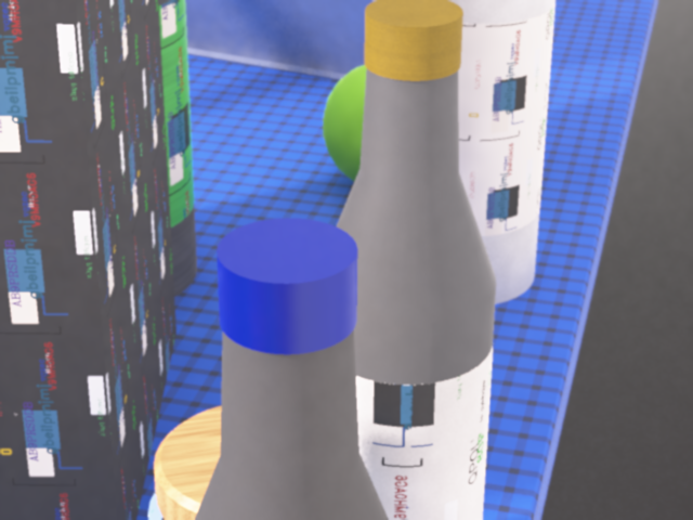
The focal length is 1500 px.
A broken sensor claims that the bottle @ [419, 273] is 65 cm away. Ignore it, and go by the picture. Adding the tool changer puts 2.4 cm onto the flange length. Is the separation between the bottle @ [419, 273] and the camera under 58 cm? Yes
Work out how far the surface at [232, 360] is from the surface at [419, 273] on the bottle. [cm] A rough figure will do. Around 16 cm, point to point.
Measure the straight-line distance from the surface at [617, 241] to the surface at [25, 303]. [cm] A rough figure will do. Straight line: 200 cm.
